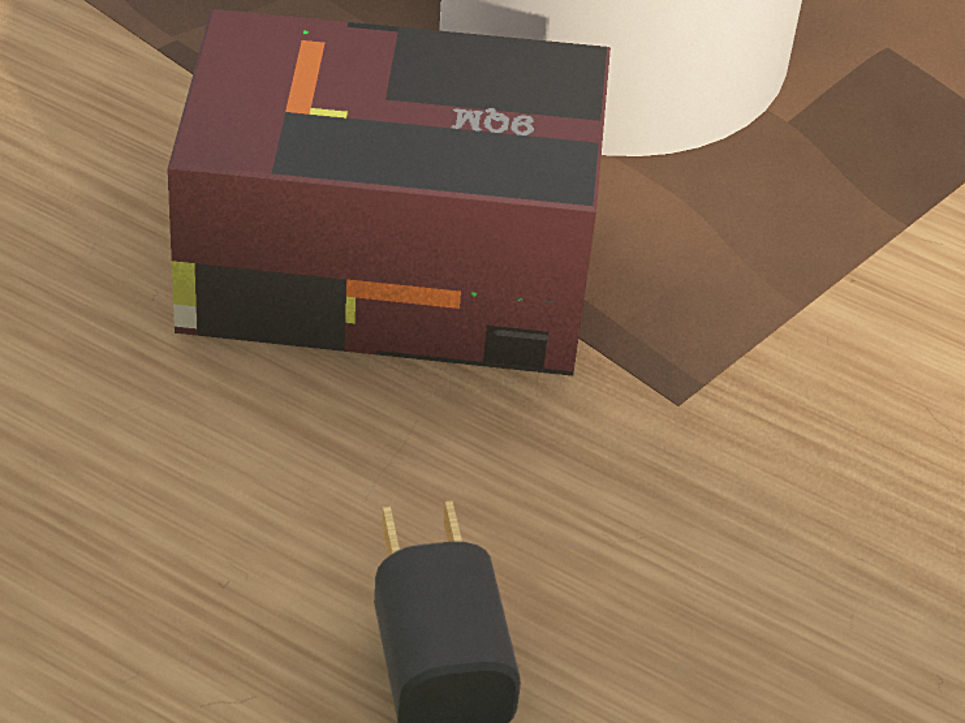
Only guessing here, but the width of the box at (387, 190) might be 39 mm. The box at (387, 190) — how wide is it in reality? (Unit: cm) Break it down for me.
Distance from the camera ≈ 47.9 cm
Endpoints: (168, 166), (595, 212)
Span in pixels = sqrt((595 - 168)^2 + (212 - 166)^2) = 429 px
Focal length ≈ 2320 px
Actual span = distance from the camera * span in pixels / focal length = 47.9 * 429 / 2320 = 8.9 cm
